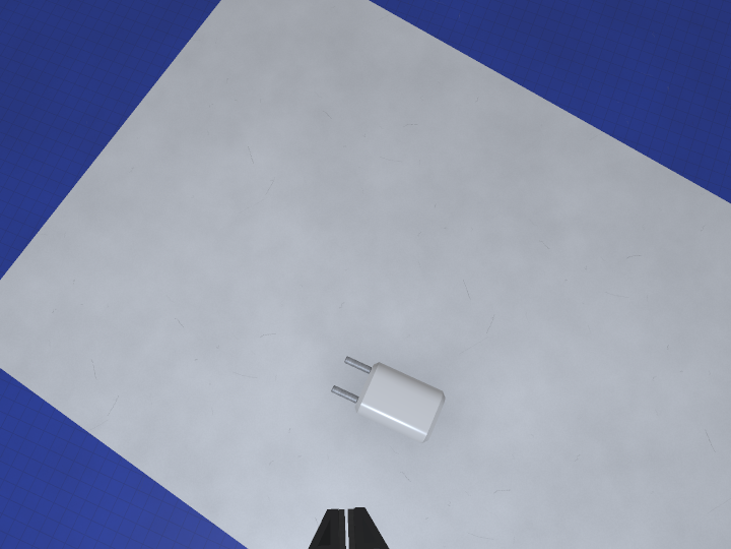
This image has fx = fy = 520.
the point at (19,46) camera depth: 372 mm.
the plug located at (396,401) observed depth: 297 mm.
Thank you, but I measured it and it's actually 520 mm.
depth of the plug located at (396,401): 520 mm.
